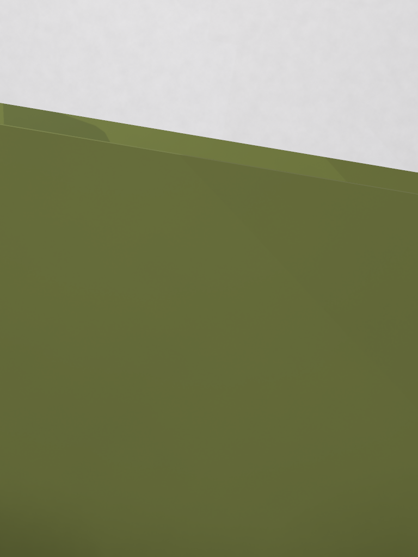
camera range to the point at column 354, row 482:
10 inches
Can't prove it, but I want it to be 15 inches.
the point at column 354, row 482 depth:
10 inches
